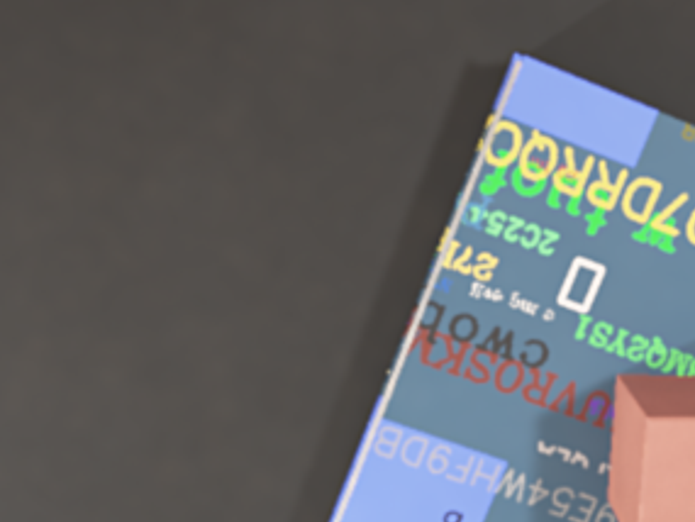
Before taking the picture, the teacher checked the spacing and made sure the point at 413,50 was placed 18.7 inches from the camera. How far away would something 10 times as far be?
187 inches

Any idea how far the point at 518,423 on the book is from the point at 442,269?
2.8 inches

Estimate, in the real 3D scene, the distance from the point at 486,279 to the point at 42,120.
7.2 inches

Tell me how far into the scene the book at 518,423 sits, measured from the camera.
18.6 inches

